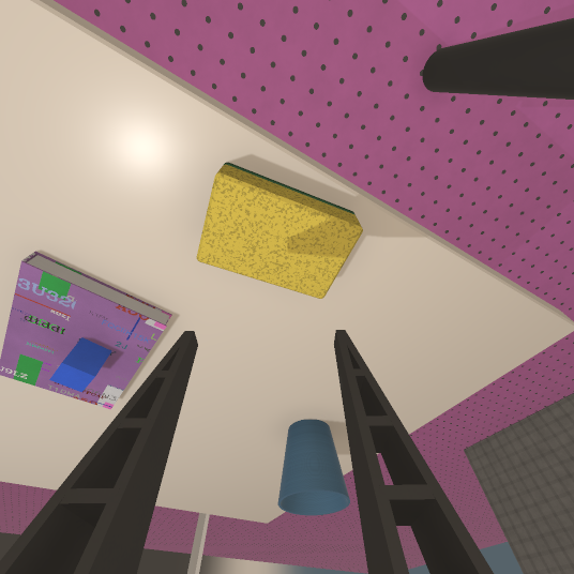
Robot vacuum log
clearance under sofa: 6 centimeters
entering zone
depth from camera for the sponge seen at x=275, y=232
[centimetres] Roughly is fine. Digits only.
19
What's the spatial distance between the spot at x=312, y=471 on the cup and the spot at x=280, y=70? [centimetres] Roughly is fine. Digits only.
85
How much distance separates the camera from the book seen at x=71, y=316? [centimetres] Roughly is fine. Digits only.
25
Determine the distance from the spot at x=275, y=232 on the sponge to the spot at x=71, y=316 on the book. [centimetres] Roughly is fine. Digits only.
21
